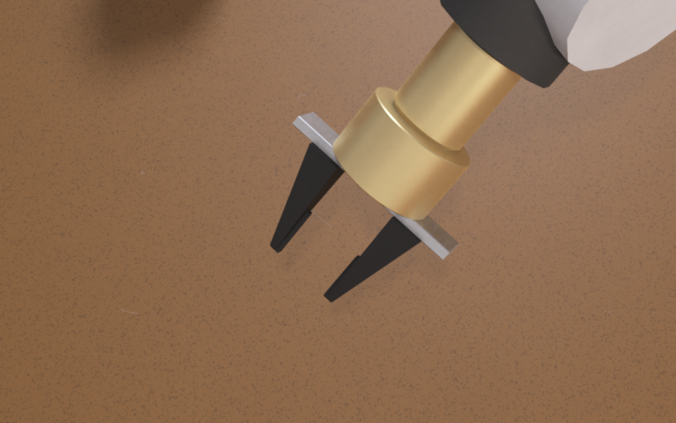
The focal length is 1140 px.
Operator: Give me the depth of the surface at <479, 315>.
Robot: Maybe 79.2 cm.
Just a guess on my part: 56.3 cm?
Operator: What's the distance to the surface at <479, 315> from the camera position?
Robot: 79.2 cm.
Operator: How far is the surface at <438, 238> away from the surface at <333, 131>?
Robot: Looks like 8.2 cm.
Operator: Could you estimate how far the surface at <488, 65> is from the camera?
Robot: It's about 55.1 cm away.
